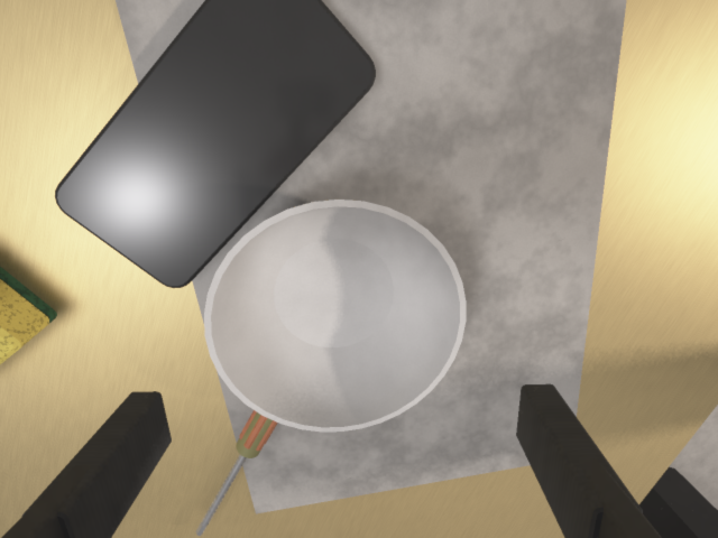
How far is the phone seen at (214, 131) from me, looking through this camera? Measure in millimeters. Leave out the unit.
188
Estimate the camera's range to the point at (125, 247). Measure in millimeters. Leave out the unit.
202
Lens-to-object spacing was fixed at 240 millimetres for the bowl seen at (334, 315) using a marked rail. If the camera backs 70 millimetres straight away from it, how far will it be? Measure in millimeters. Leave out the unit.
310
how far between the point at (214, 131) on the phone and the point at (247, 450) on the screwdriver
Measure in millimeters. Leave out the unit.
184
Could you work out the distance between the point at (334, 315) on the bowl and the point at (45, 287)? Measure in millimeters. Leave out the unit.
154
